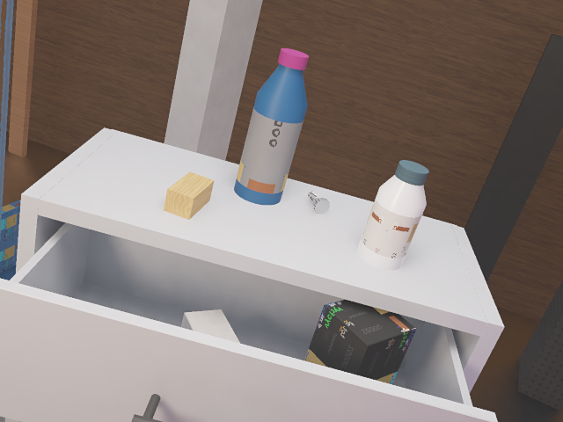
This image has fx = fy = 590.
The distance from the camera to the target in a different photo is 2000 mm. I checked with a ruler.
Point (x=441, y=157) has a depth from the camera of 3268 mm.
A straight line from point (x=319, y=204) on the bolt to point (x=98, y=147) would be 264 mm long.
